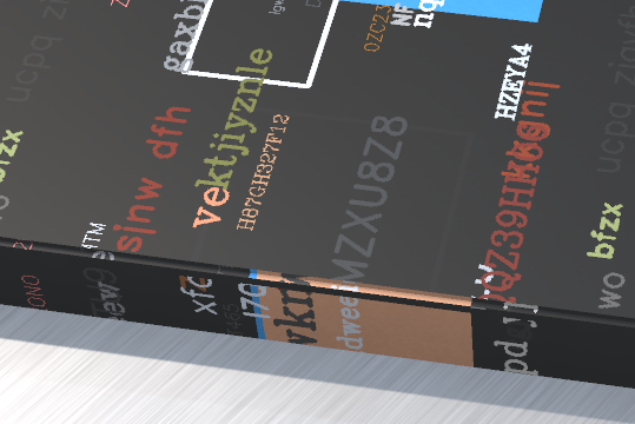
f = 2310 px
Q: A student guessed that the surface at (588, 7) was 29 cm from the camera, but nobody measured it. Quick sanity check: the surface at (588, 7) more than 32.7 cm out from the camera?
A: Yes.
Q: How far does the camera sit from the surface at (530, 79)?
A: 38.5 cm.
